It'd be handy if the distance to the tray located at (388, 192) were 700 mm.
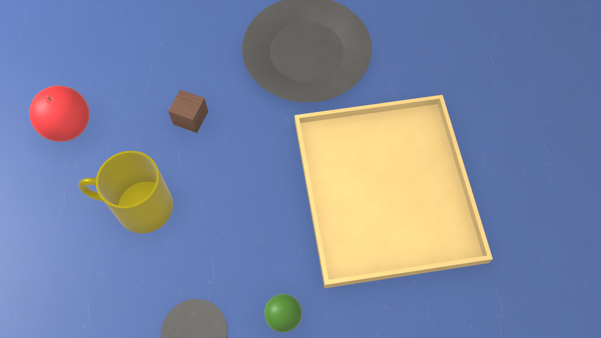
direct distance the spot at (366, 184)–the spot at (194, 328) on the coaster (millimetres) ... 317
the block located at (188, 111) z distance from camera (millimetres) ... 893
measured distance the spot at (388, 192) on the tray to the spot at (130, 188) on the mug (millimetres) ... 379
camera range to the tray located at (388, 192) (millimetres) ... 880
